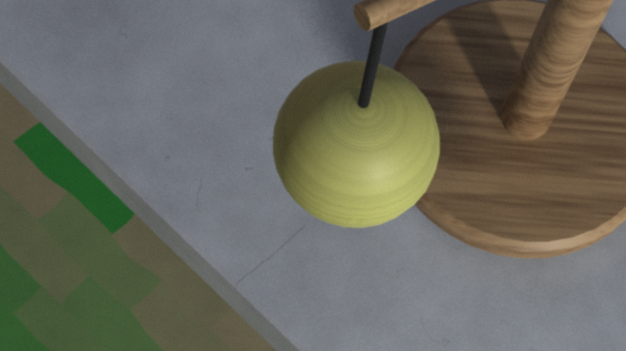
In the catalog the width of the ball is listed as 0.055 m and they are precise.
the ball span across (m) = 0.055
